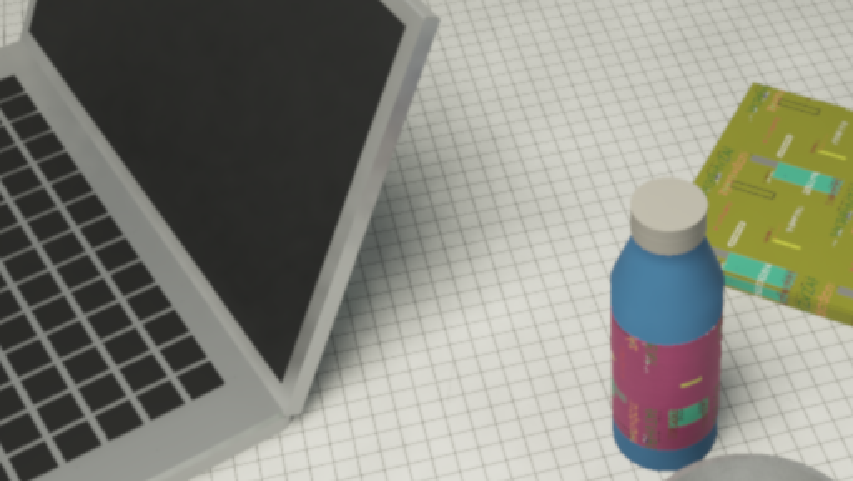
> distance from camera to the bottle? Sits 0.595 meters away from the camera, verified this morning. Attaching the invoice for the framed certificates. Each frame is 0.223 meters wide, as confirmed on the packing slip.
0.595 meters
